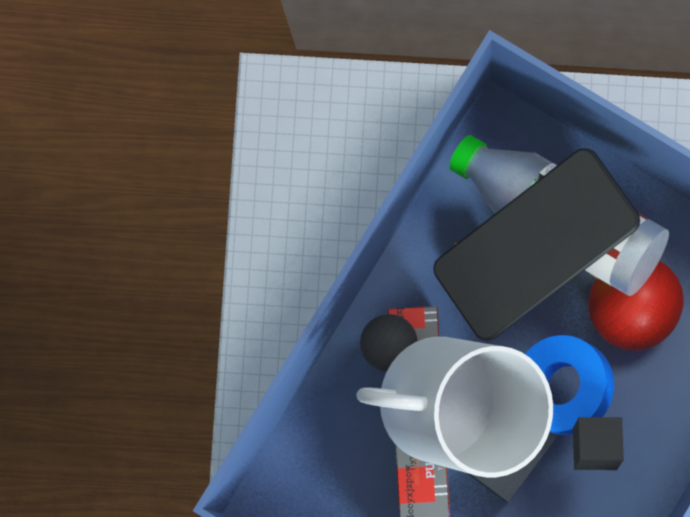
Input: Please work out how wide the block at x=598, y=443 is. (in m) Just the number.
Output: 0.04
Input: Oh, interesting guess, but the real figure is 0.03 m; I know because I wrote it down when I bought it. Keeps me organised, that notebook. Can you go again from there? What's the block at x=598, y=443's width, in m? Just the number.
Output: 0.03
